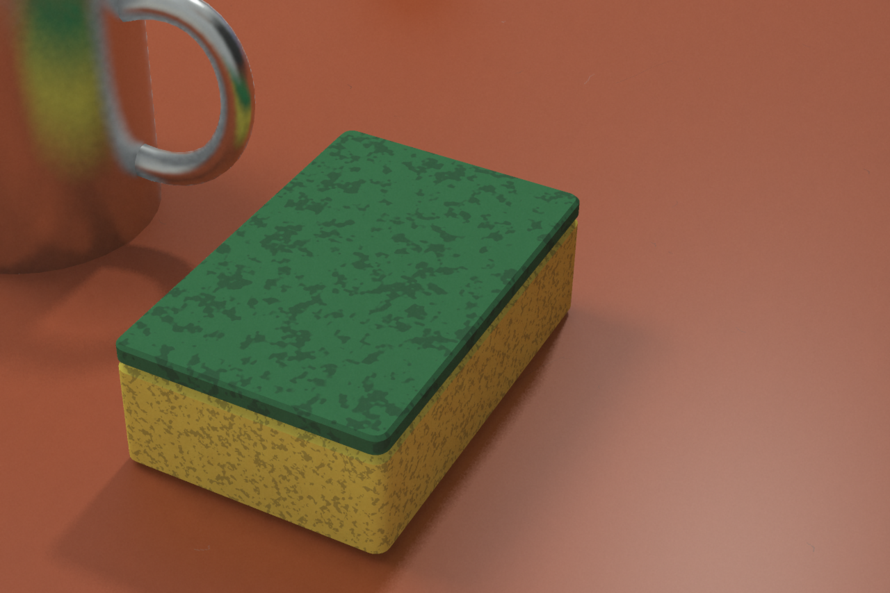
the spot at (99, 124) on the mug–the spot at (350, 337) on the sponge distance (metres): 0.116
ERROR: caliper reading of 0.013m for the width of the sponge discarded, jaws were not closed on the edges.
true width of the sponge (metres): 0.082
